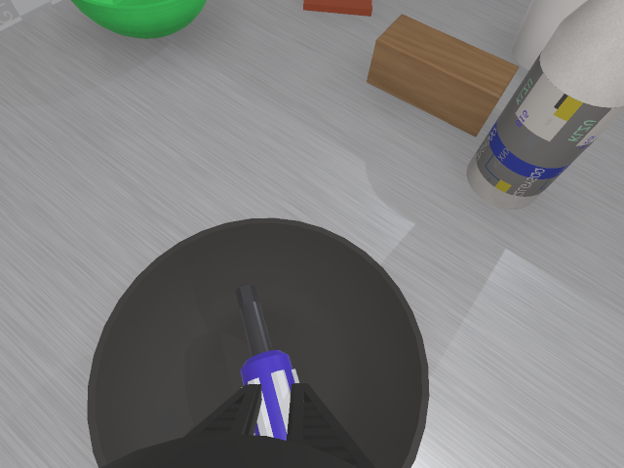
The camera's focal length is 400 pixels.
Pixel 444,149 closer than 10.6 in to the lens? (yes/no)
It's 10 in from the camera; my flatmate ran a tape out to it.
yes

